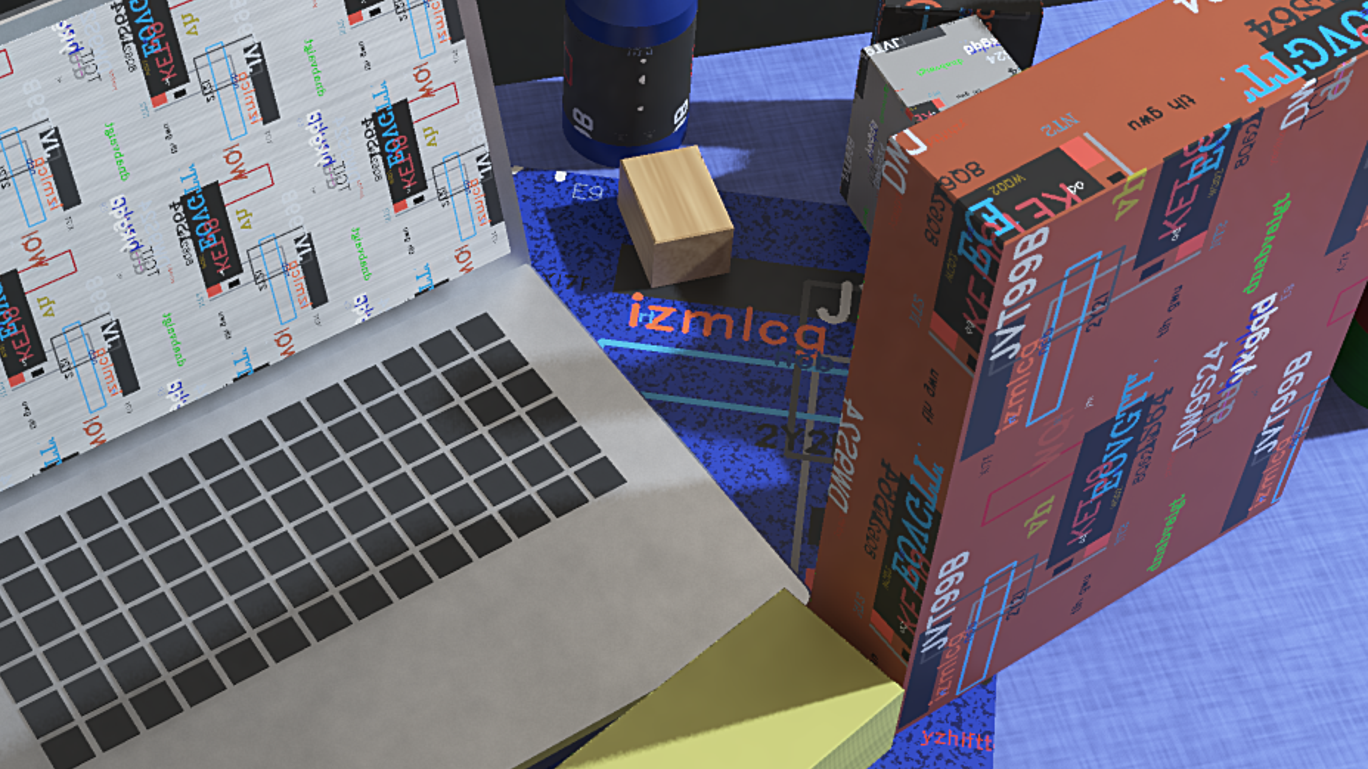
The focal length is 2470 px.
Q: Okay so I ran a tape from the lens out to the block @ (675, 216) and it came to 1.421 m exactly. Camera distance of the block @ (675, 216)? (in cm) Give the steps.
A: Depth: about 142.1 cm (your figure)
Answer: 142.1 cm
